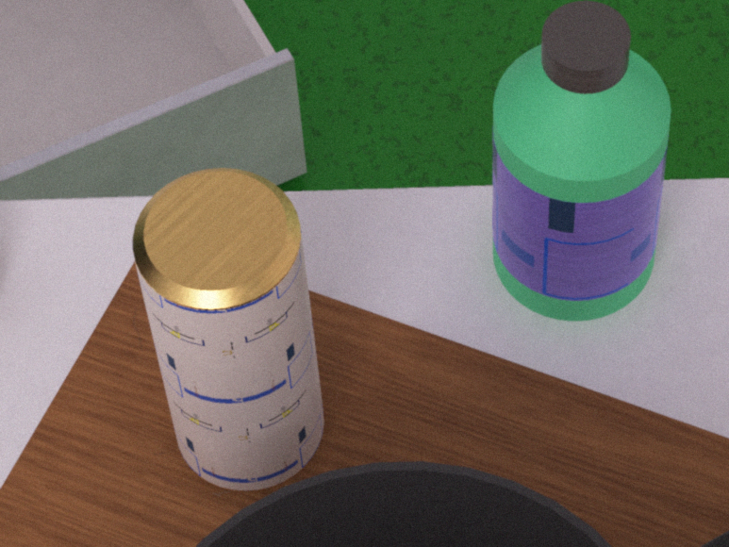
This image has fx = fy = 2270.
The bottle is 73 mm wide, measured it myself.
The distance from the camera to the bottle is 930 mm.
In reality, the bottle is 73 mm wide.
